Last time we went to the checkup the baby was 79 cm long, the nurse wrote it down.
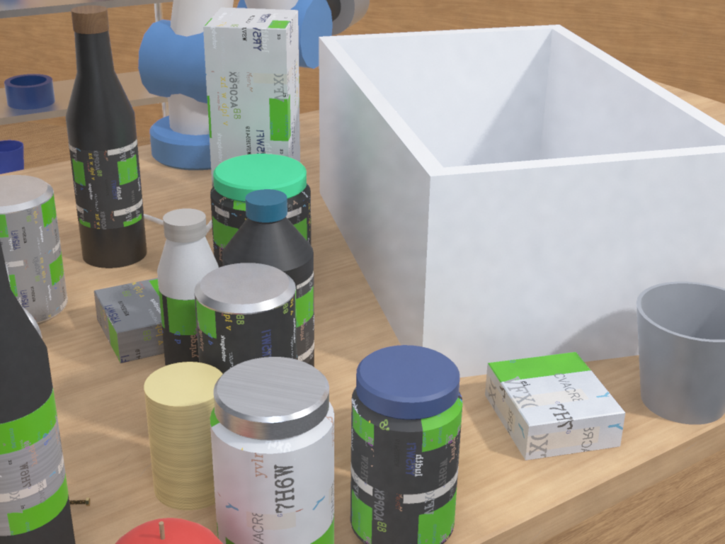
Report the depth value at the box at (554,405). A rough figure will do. 73 cm.
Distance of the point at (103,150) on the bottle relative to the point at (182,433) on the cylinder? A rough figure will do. 36 cm.
